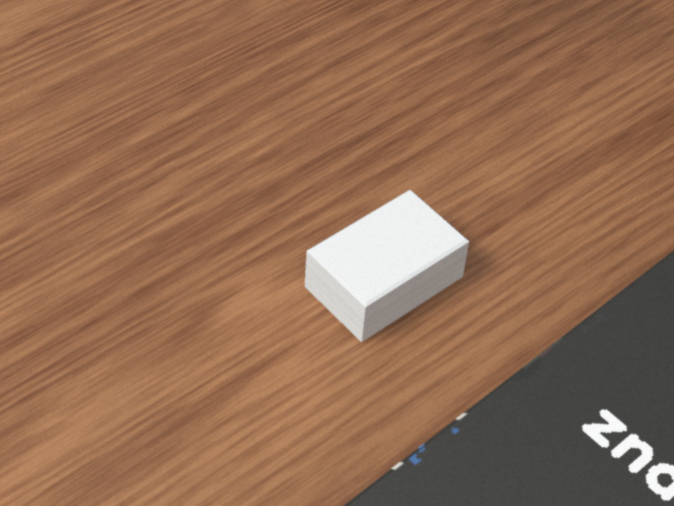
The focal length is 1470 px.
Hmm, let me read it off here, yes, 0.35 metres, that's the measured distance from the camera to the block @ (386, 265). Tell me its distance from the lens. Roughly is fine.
0.35 metres.

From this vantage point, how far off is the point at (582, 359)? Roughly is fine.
0.25 metres.

